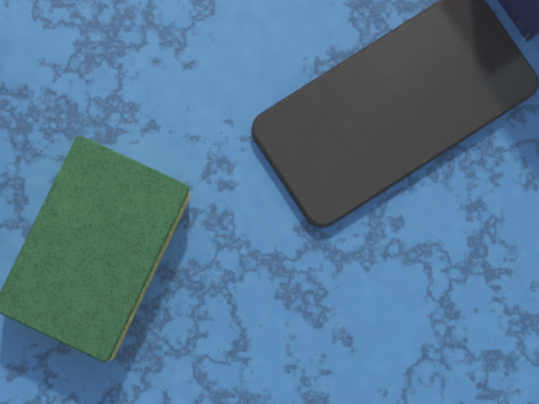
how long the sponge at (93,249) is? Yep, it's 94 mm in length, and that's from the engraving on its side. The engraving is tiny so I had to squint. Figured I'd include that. 94 mm
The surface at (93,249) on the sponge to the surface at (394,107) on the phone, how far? 170 mm
